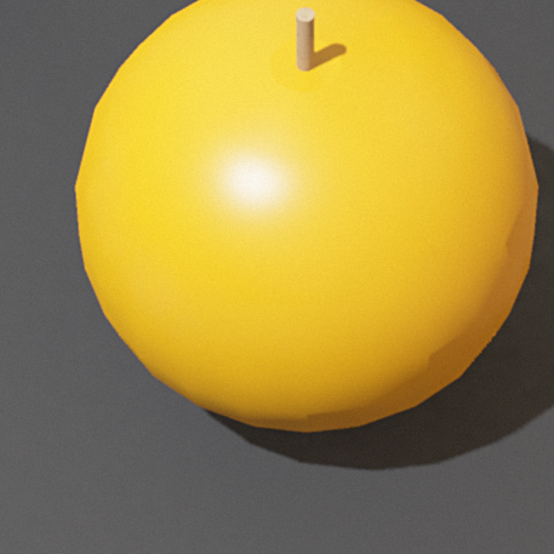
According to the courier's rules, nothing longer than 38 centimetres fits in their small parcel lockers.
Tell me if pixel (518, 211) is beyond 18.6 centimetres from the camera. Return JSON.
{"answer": true}
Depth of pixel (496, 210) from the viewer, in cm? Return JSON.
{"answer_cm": 28.5}
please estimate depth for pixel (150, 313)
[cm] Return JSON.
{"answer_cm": 28.6}
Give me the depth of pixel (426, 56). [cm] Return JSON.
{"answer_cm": 28.6}
